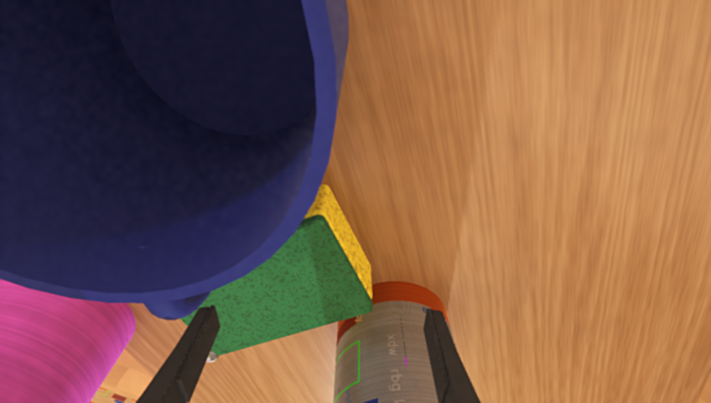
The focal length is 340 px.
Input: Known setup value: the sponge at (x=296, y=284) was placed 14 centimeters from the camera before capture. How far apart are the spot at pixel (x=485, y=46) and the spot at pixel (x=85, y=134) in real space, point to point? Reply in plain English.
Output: The straight-line distance between the spot at pixel (x=485, y=46) and the spot at pixel (x=85, y=134) is 12.7 centimeters.
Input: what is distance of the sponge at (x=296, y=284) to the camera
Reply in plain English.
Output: The distance between the lens and the sponge at (x=296, y=284) is 14 centimeters.
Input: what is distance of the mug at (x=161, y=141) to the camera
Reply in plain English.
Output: The mug at (x=161, y=141) sits 11.2 centimeters from the camera.
